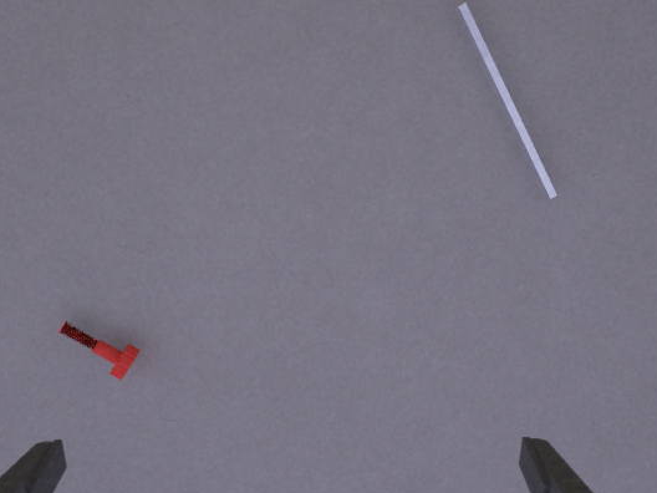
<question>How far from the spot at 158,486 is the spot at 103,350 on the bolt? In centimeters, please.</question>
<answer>7.9</answer>
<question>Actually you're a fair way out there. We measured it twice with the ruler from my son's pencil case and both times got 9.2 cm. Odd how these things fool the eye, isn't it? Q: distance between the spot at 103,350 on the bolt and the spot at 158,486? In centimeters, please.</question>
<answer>9.2</answer>
